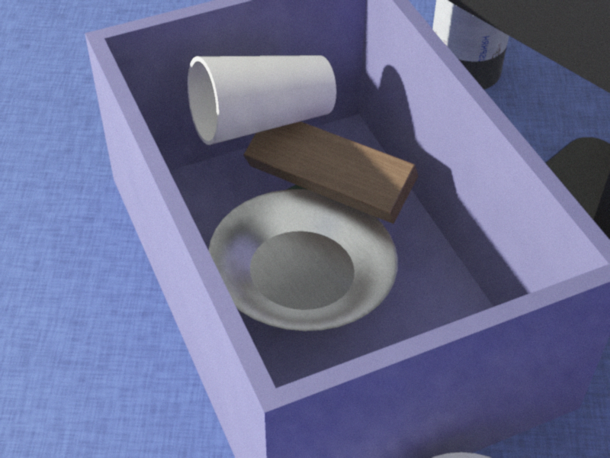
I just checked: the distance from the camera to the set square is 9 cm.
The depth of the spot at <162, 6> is 110 cm.
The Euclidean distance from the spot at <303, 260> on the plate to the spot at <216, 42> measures 20 cm.
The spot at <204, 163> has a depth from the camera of 94 cm.
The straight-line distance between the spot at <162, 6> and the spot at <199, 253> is 53 cm.
